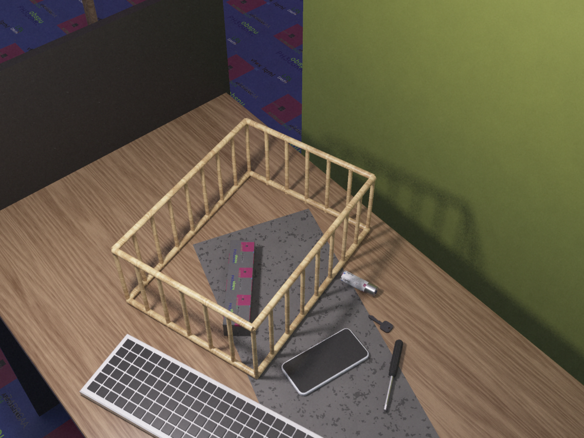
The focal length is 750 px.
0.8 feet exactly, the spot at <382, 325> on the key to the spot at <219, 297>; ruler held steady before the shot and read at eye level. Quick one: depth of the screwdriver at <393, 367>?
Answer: 3.4 feet
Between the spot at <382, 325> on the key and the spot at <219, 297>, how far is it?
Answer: 0.8 feet
